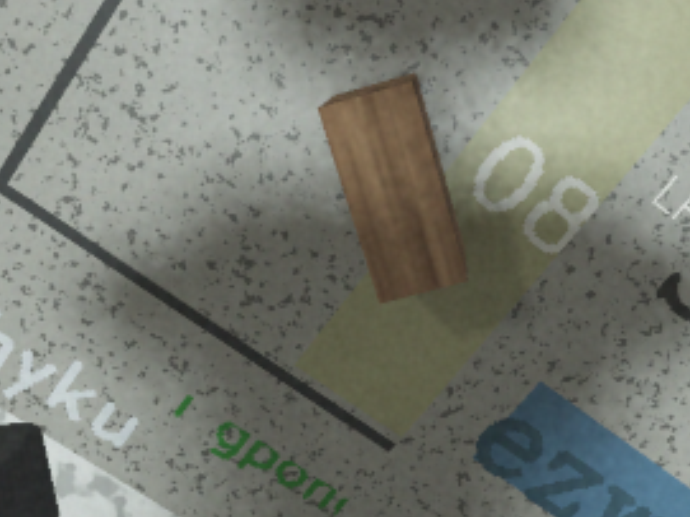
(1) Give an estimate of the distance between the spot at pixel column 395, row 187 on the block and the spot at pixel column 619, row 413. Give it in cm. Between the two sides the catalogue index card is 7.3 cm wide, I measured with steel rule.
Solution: 8.8 cm
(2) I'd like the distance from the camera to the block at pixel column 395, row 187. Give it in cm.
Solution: 15.5 cm
